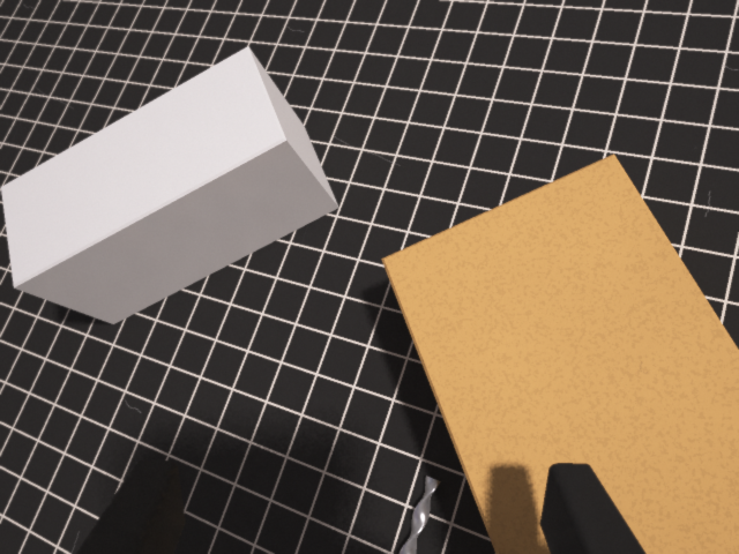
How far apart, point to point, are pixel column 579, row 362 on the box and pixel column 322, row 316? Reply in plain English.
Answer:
Looks like 9.5 cm.
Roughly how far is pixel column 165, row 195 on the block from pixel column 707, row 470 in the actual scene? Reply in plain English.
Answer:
Roughly 16.5 cm.
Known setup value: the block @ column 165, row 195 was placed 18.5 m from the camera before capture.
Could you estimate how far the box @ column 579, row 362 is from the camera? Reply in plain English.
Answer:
It's 14.6 cm away.
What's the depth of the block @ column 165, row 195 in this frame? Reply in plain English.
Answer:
It looks closer to 18.5 cm, so I'd double-check that 18.5 m.
